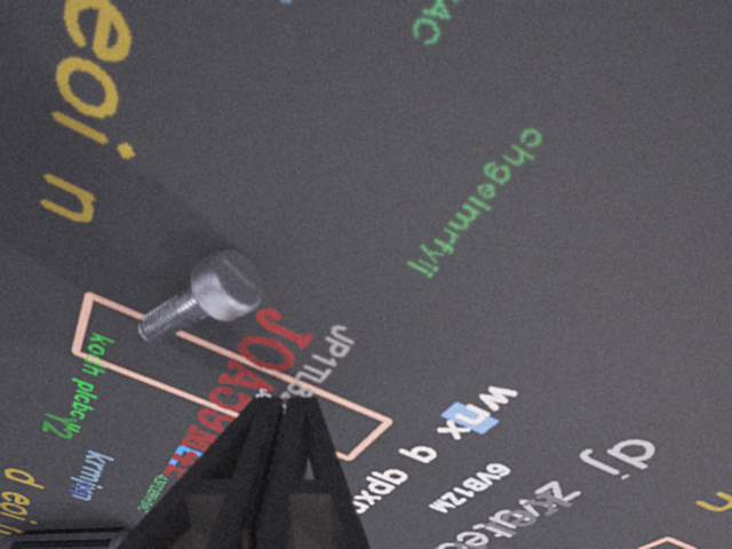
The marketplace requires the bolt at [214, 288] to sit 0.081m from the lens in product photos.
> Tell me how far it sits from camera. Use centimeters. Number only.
7.4
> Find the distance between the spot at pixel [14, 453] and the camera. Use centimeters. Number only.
13.4
